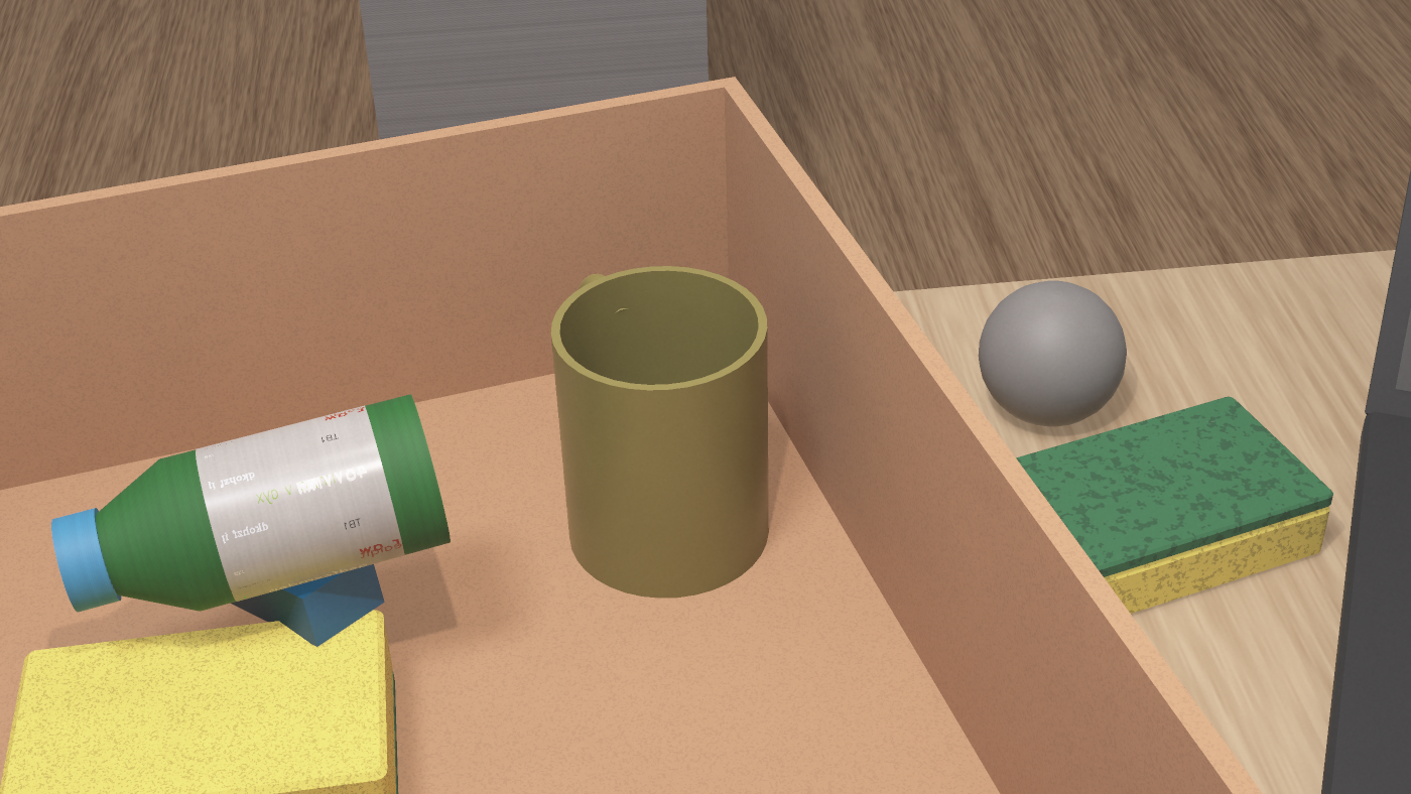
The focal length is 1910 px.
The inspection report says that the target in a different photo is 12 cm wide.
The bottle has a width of 4.8 cm.
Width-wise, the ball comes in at 5.5 cm.
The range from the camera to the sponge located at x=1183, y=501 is 67.1 cm.
